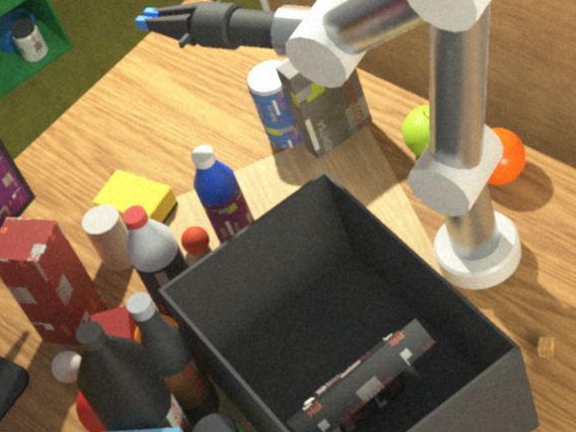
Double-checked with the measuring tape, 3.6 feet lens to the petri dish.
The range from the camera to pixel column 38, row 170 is 7.5 feet.
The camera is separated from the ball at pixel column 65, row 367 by 6.5 feet.
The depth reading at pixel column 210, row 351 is 5.8 feet.
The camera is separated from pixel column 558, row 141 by 7.4 feet.
